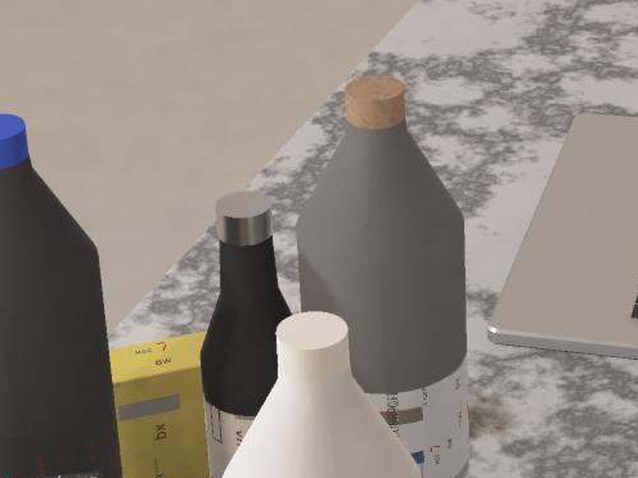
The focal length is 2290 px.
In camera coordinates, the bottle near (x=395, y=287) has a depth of 1163 millimeters.
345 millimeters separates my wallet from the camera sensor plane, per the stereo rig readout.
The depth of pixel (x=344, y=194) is 1161 millimeters.
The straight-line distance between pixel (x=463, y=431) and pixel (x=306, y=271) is 132 millimeters.
